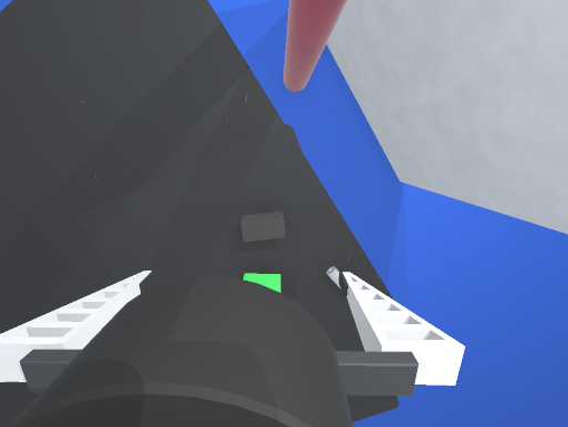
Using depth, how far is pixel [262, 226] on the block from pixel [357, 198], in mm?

749 mm

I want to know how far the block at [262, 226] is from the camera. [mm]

386 mm

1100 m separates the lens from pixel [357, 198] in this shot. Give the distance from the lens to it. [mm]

Roughly 1051 mm. The 1100 m figure must have the wrong number or unit.

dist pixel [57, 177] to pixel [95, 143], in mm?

84 mm

